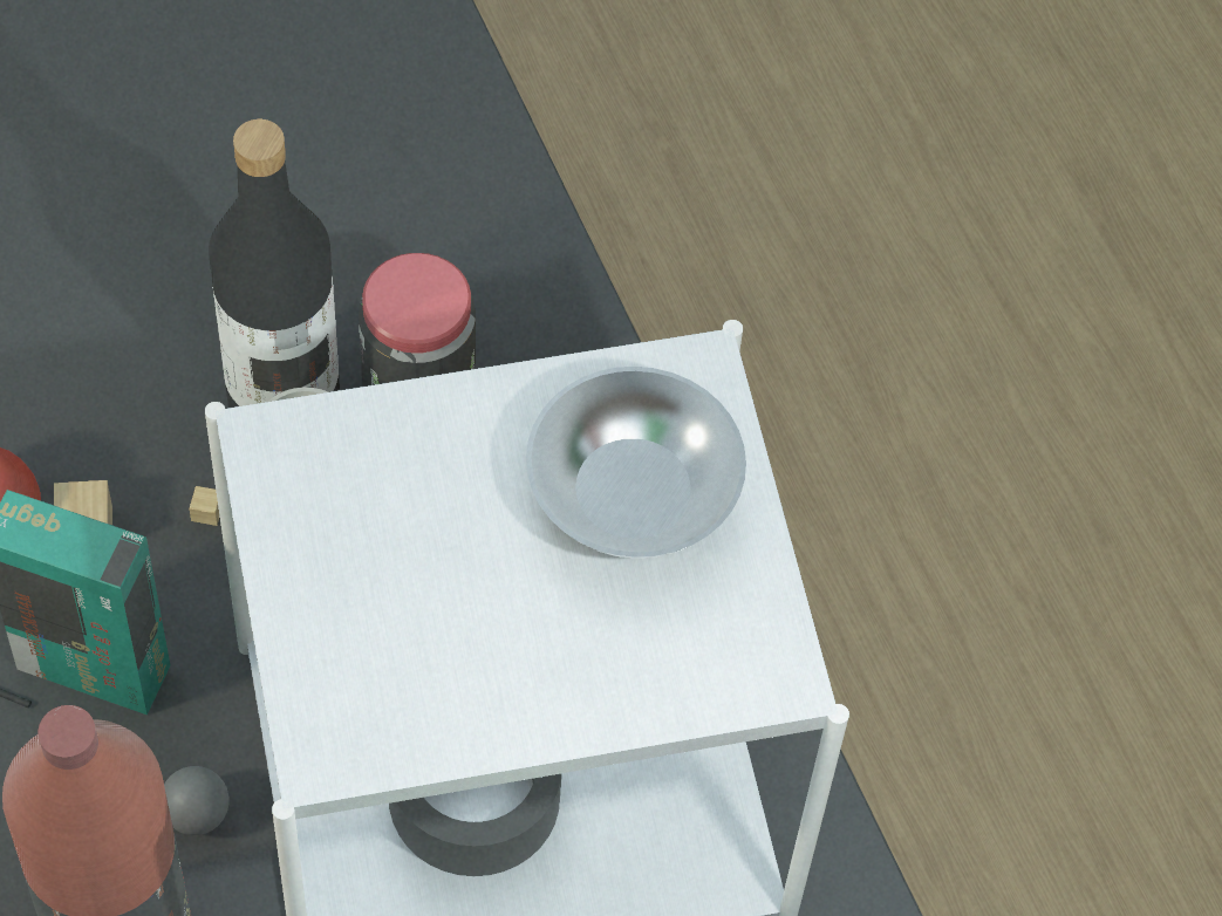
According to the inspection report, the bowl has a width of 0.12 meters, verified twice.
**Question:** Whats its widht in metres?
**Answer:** 0.12 meters.

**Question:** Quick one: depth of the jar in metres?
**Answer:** 1.98 meters.

